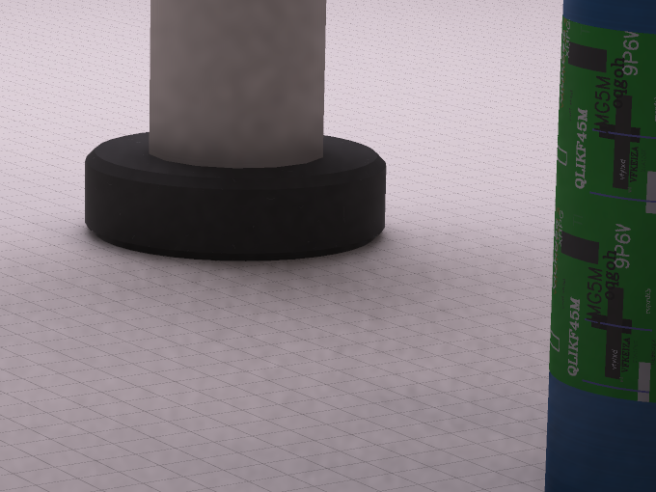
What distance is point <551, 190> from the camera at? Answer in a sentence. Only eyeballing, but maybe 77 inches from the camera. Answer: I'd say 57.1 inches.
